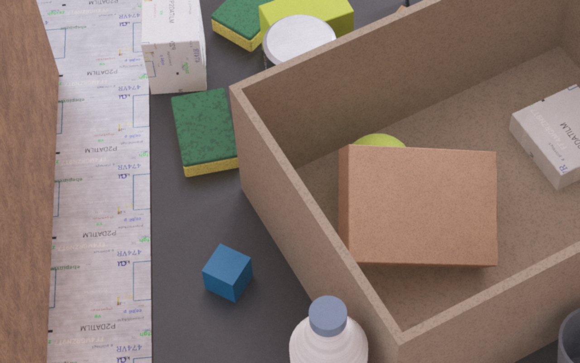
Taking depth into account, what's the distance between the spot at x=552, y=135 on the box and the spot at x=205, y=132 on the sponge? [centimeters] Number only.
36
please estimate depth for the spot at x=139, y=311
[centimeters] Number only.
193
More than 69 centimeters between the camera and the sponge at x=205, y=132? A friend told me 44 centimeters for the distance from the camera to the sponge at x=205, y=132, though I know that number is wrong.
Yes.
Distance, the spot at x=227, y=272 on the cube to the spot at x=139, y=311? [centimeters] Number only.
81
